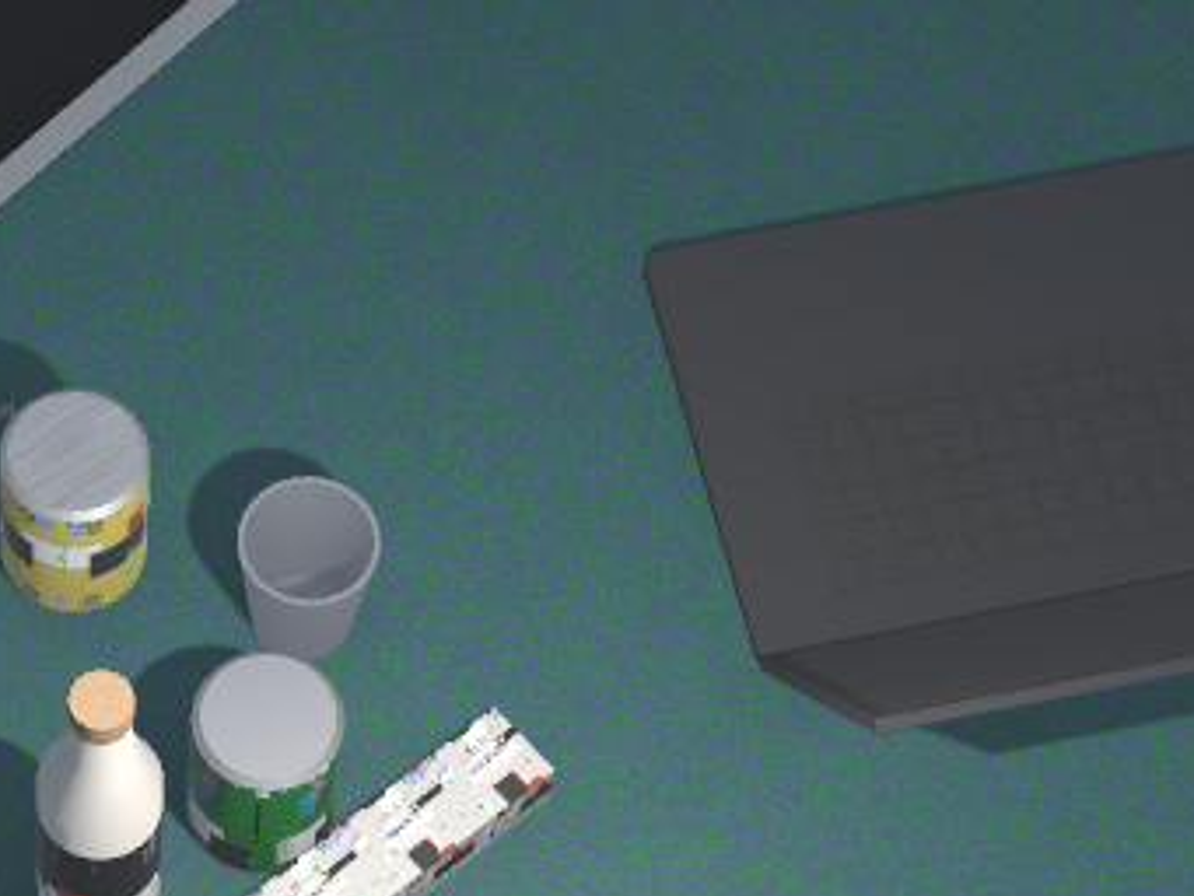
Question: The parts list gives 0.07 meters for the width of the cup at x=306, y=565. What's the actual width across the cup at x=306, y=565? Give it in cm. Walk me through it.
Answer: True size = 7.0 cm (your figure)
There's nothing to calculate: the width is 7.0 cm.
